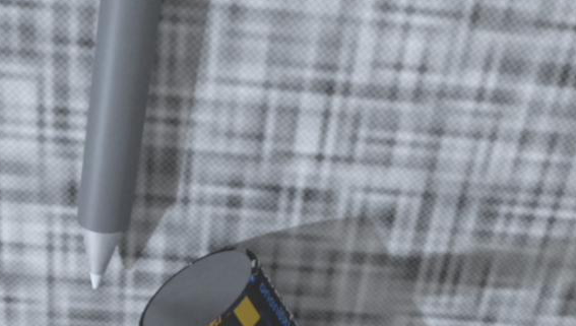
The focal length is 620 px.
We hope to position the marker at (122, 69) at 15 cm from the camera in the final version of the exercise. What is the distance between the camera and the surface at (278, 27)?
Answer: About 14.1 cm.
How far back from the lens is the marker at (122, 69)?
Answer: About 12.9 cm.
